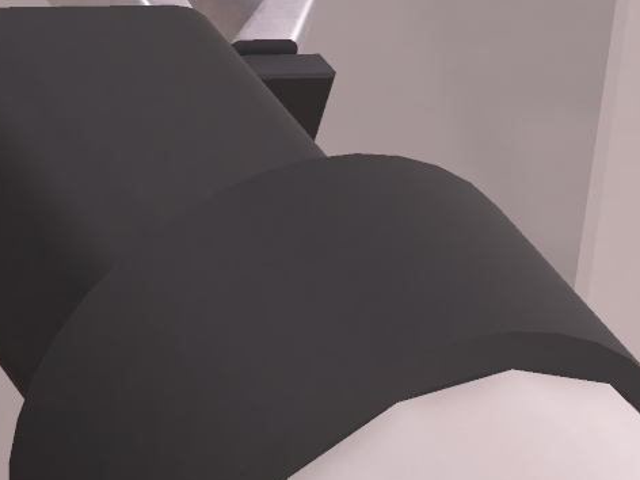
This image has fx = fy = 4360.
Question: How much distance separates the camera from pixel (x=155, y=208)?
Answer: 53.5 cm

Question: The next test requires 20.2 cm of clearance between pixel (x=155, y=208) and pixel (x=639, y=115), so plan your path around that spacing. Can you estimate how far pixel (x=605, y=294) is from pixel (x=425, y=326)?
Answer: 127.8 cm

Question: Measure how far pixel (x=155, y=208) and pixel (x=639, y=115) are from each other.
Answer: 135.4 cm

